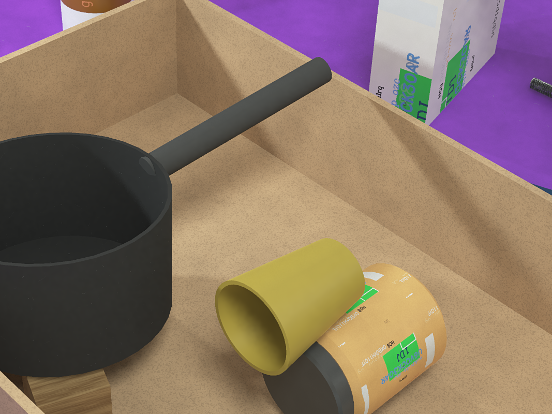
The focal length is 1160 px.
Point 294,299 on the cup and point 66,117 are 39.9 cm apart.
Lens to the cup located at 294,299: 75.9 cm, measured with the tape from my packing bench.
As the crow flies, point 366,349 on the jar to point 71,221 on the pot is 28.2 cm.
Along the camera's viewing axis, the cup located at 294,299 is 75.9 cm out.
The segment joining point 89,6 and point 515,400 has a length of 62.1 cm.
